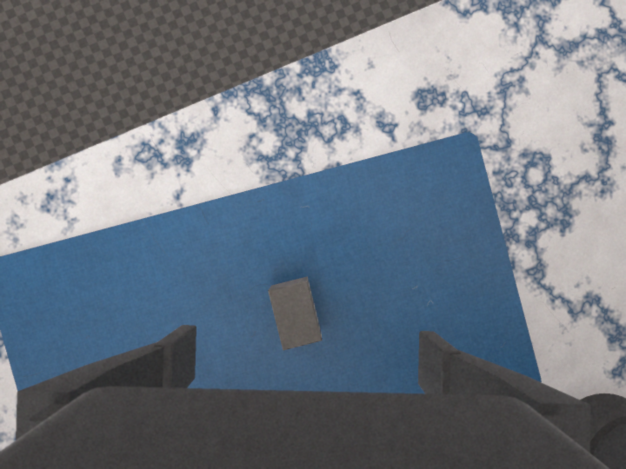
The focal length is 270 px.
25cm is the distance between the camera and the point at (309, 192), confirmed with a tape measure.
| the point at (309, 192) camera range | 25cm |
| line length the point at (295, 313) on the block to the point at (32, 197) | 26cm |
